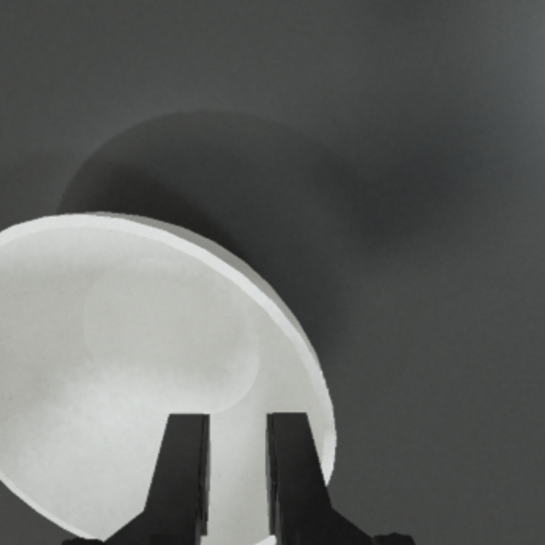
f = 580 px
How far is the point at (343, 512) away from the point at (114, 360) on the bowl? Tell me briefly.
Approximately 10 cm.
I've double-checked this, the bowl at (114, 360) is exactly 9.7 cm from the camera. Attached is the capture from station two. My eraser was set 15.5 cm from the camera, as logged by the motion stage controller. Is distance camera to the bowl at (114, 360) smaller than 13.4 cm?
Yep.
